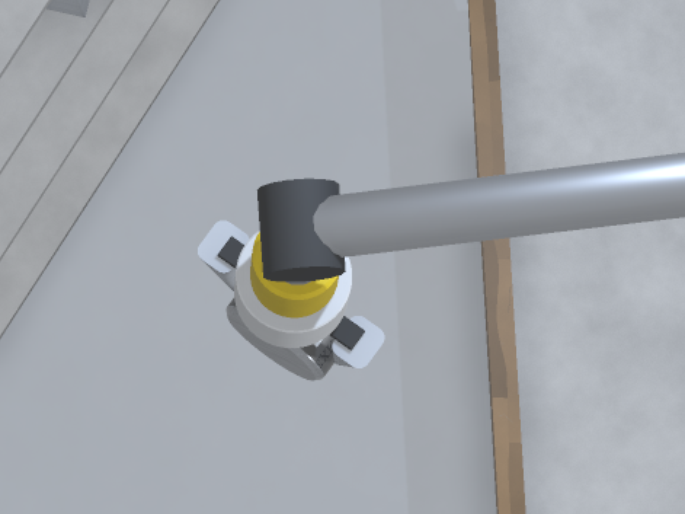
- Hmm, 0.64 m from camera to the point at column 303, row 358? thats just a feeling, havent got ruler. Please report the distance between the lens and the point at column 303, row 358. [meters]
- 2.99 m
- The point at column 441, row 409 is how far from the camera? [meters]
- 4.16 m
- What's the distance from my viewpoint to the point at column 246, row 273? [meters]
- 2.85 m
